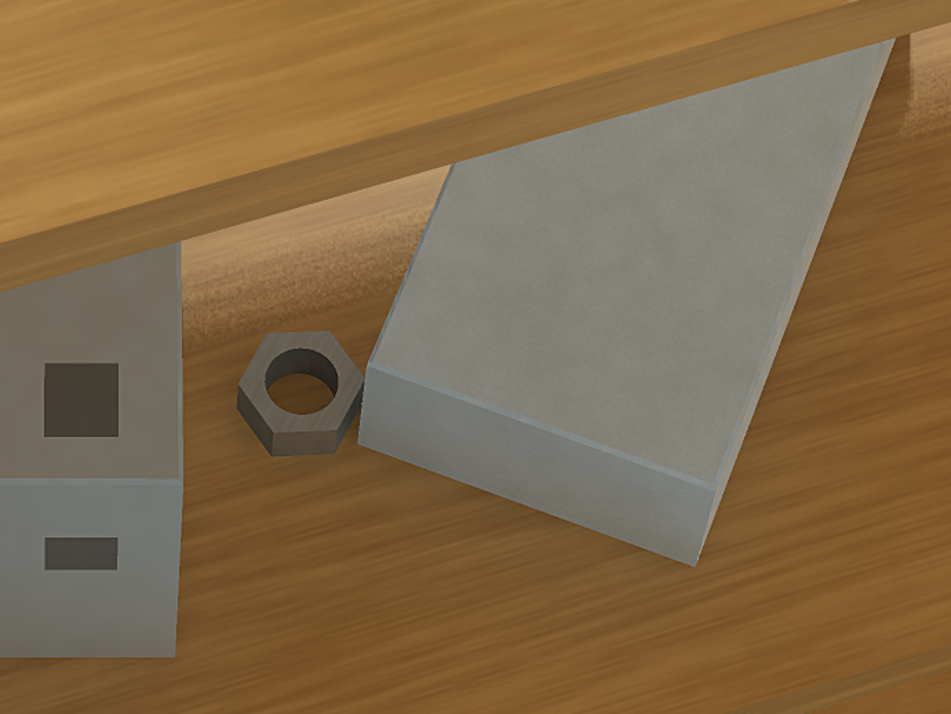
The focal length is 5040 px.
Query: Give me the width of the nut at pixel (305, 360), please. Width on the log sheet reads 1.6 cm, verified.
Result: 1.6 cm.
